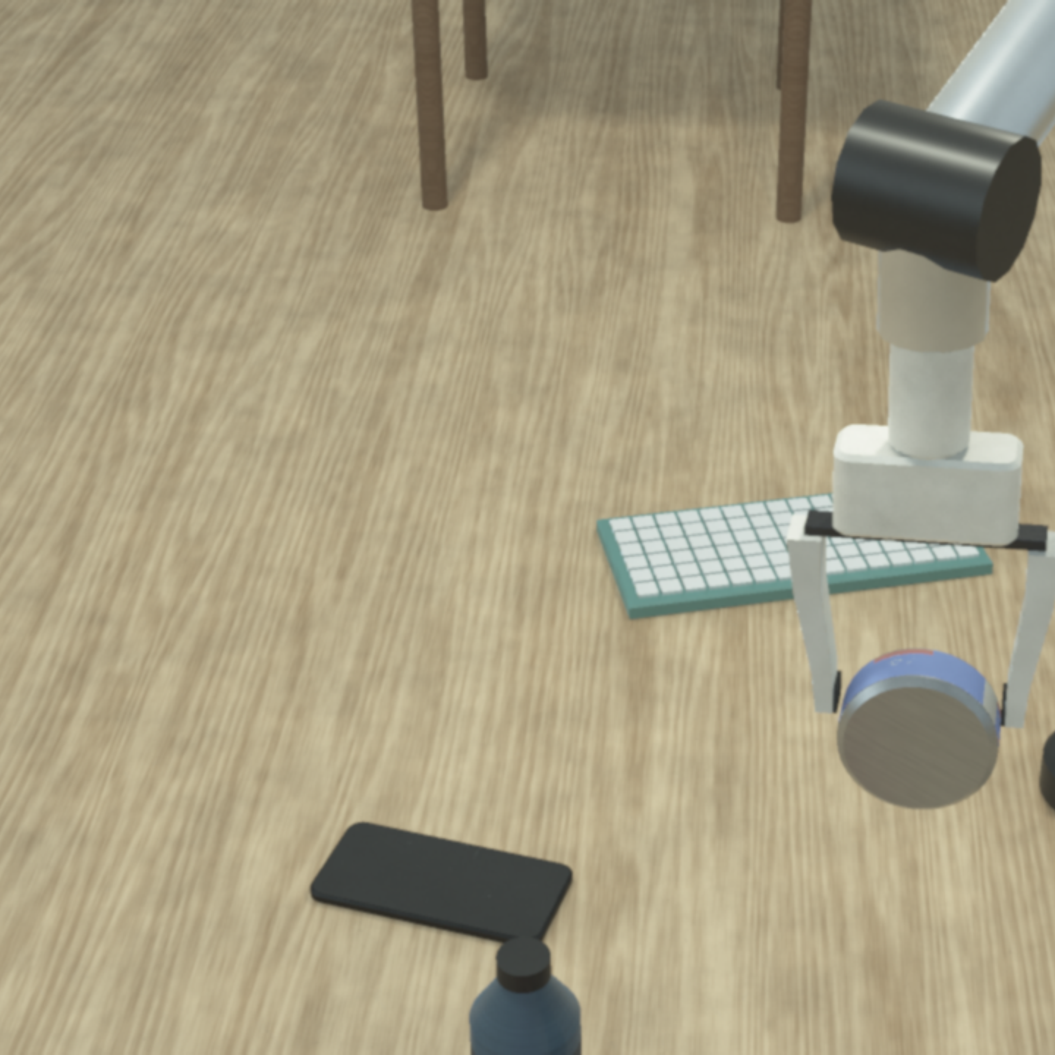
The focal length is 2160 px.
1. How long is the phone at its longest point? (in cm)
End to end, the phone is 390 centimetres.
It looks closer to 15.9 centimetres, so I'd double-check that 390 centimetres.
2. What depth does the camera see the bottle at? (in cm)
It's about 116.9 centimetres away.
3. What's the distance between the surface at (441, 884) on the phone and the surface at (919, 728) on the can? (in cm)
approx 43.2 centimetres
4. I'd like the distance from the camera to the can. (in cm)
Its depth is about 112.2 centimetres.
